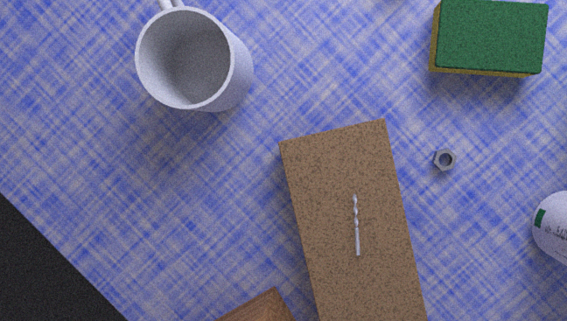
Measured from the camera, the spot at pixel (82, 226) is 18.6 in away.
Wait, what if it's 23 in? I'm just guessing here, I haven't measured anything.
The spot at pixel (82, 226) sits 18.6 in from the camera.
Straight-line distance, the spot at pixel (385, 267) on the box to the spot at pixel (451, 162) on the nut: 4.6 in.
